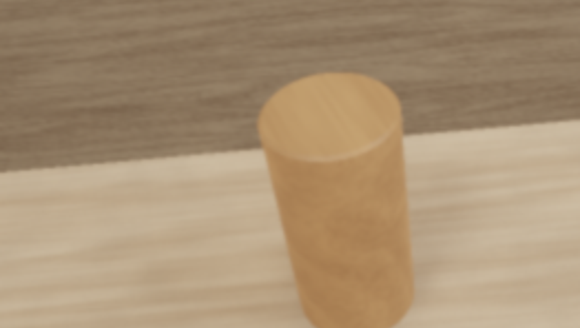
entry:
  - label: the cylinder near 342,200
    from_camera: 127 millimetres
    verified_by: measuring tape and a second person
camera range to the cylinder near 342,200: 127 millimetres
